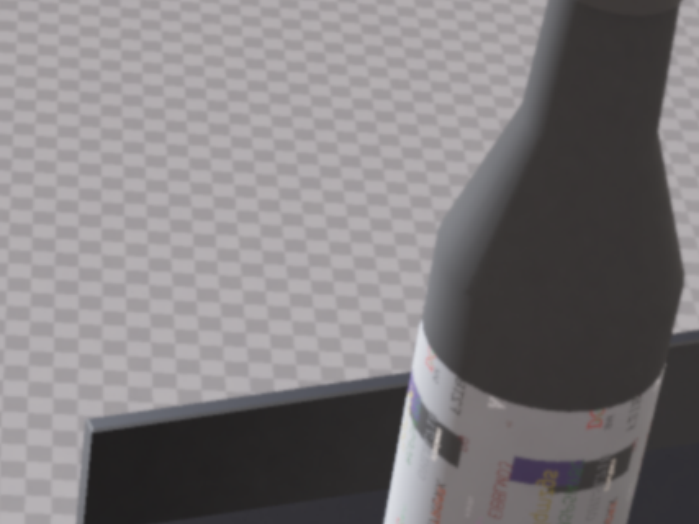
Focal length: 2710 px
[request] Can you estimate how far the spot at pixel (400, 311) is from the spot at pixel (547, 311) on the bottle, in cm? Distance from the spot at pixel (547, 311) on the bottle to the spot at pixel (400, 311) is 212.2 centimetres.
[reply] 212.2 centimetres
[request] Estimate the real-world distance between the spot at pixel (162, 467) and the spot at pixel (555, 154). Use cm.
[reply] 39.6 centimetres
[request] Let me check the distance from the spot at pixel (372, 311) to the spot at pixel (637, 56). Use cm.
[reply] 213.8 centimetres
